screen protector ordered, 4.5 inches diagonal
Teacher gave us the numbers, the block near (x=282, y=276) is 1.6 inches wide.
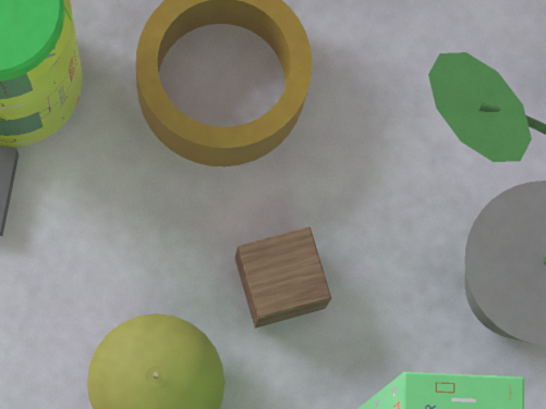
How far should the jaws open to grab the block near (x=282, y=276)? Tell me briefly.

I'll go with the given 1.6 inches.

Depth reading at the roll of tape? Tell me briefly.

The depth is 35.8 inches.

